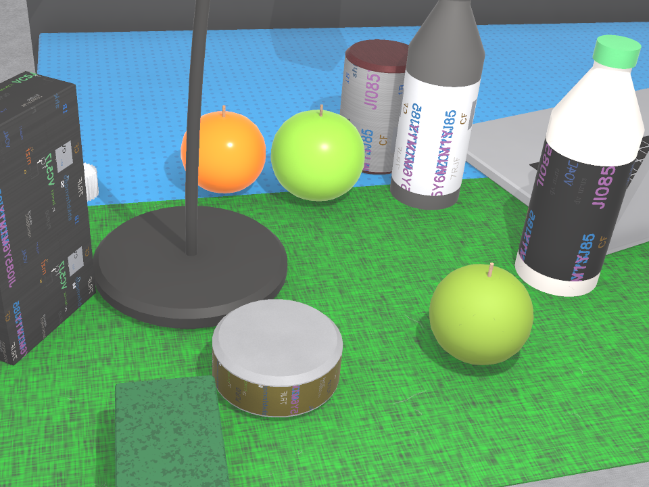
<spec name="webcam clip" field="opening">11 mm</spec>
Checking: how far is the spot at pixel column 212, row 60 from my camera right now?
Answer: I'd estimate 1018 mm.
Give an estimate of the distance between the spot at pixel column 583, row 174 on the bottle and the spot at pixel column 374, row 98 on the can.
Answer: 225 mm
